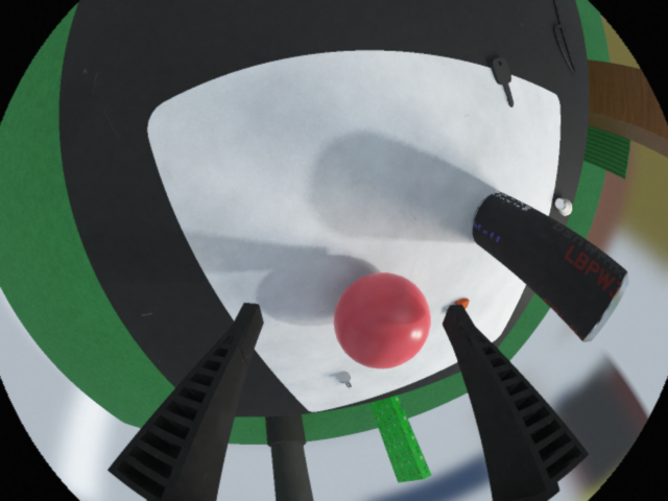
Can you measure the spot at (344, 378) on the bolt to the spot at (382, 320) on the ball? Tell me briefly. They're about 15.6 cm apart.
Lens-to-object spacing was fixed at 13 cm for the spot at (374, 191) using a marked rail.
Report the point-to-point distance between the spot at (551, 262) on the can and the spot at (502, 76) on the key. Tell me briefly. 13.9 cm
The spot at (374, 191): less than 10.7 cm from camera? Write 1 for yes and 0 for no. 0
